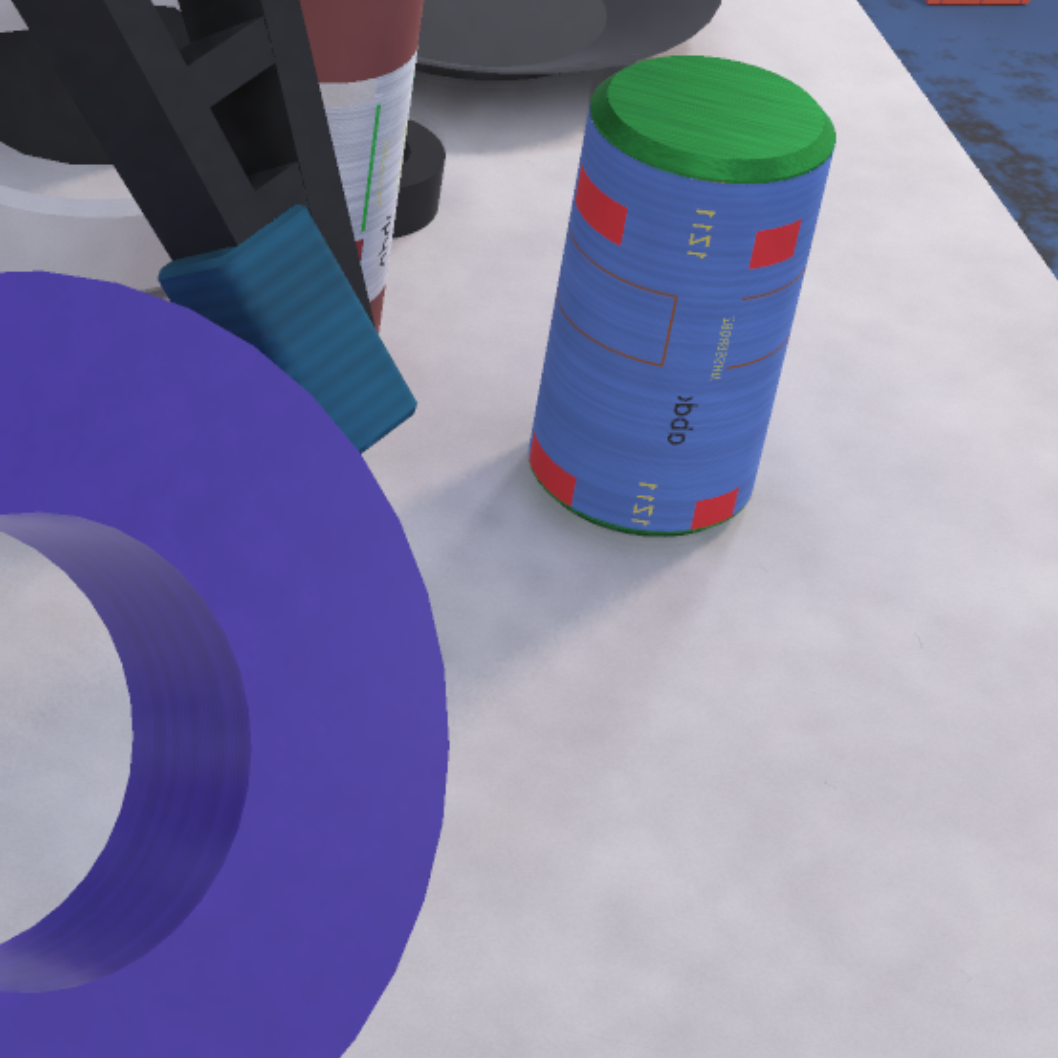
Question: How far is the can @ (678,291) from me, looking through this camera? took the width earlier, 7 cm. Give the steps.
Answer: True size ≈ 7.0 cm (your figure)
Edge pixels: (561, 273), (792, 319)
Apparent size = sqrt((792 - 561)^2 + (319 - 273)^2) = 236 px
Focal length ≈ 2900 px
Distance = focal length * true size / apparent size = 2900 * 7.0 / 236 = 86.0 cm
